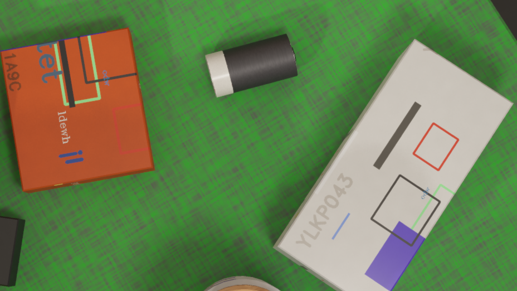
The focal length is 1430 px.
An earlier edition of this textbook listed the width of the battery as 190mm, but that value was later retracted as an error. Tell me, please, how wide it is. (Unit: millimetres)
25

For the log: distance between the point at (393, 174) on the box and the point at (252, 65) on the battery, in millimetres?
113

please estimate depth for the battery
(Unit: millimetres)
836

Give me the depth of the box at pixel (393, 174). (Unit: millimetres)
772

